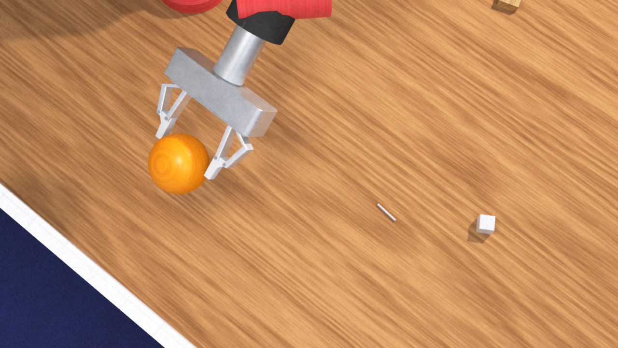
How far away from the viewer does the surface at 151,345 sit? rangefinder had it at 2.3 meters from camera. 2.3 meters.
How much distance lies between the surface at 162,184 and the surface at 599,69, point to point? 0.992 meters.
